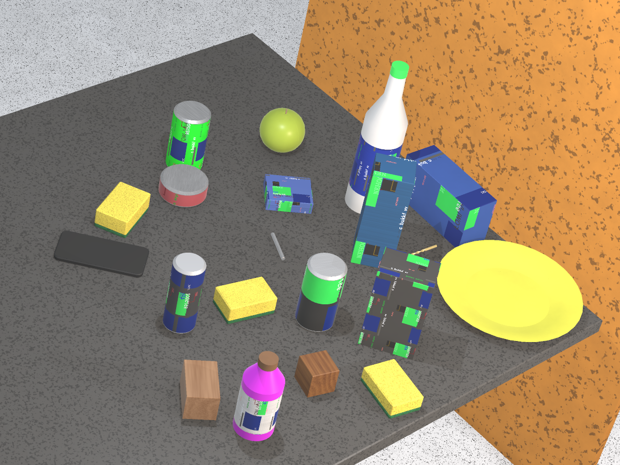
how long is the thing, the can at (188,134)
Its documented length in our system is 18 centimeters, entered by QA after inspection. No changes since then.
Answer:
18 centimeters
